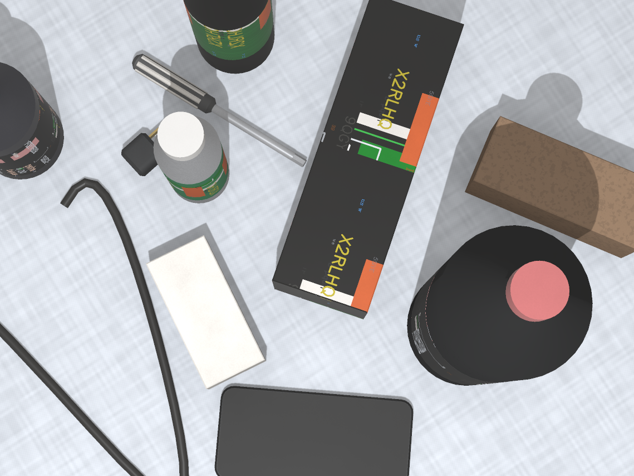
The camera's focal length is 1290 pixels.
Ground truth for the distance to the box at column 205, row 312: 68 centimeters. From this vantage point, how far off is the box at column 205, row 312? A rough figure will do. 68 centimeters.
